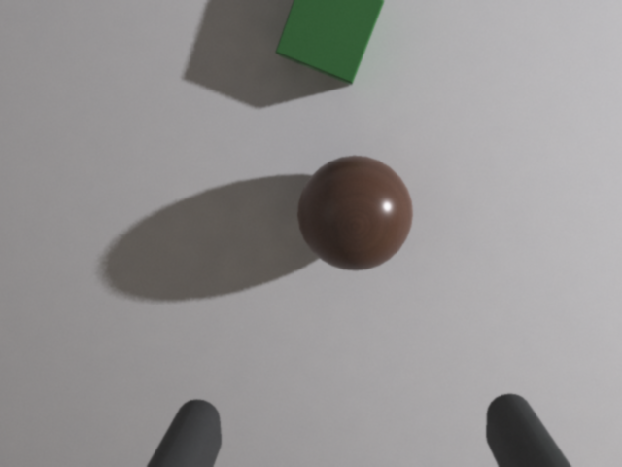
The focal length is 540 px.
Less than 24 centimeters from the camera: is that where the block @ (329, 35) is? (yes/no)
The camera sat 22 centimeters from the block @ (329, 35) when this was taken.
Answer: yes
